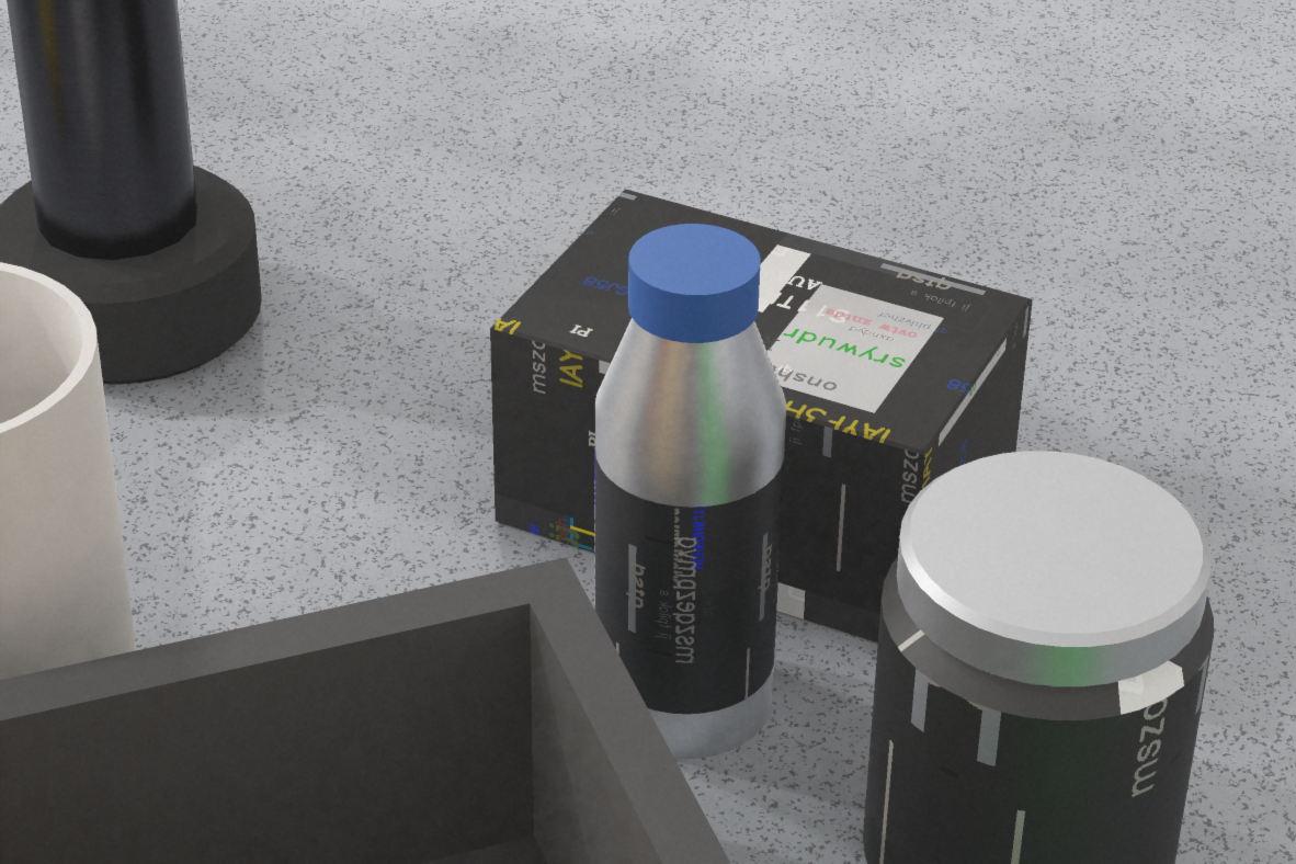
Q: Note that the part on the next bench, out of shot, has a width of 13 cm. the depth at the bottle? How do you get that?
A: Physical size ≈ 4.4 cm
Edges: (595, 491), (782, 491)
Size in pixels = 782 - 595 = 187 px
Focal length ≈ 2810 px
Depth = focal length * physical size / size in pixels = 2810 * 4.4 / 187 = 66.1 cm
